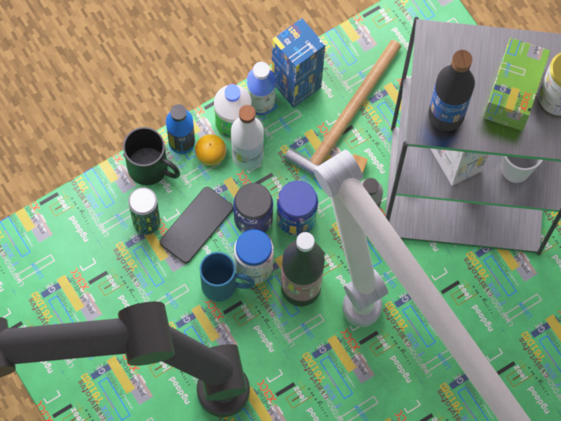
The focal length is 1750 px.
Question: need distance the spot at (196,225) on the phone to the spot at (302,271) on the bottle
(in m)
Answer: around 0.32 m

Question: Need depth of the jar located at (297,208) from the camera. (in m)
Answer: around 3.24 m

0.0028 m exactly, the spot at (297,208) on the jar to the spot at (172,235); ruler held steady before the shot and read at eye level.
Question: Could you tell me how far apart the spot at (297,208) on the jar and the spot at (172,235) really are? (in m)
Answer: About 0.26 m, going by the photo. Is 0.0028 m a typo?

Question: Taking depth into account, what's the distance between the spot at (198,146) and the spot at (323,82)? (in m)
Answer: around 0.29 m

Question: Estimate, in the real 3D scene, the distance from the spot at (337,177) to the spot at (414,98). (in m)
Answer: around 0.19 m

